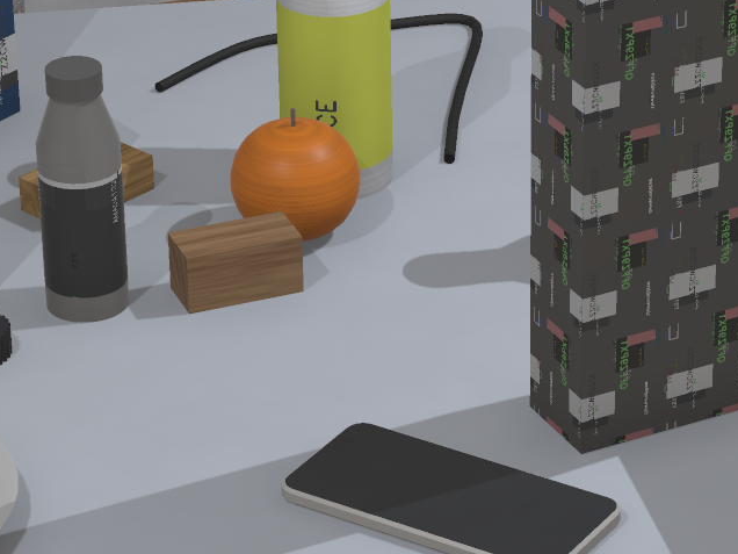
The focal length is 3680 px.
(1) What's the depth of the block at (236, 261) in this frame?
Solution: 6.5 feet
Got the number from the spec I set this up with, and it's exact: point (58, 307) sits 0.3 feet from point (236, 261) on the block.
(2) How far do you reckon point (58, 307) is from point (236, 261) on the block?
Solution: 0.3 feet
